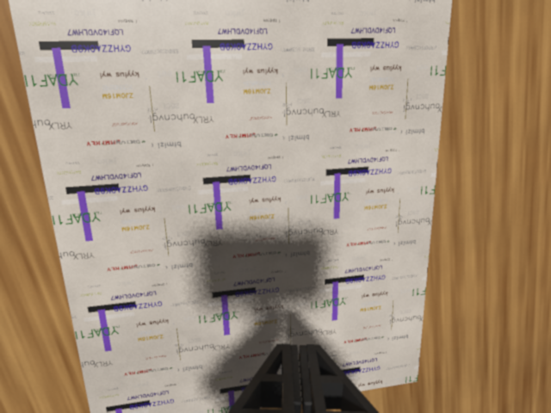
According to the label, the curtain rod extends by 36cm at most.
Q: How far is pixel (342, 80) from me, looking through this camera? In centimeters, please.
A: 21.3 cm.
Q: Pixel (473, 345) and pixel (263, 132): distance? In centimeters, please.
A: 20.9 cm.
